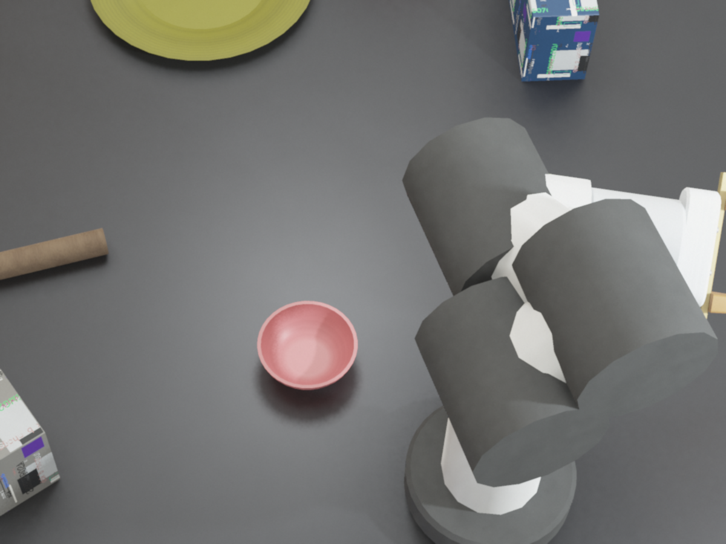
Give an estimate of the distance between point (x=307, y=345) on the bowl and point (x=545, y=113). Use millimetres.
357
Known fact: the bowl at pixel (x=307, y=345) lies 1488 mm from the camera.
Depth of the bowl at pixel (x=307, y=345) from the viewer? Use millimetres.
1488
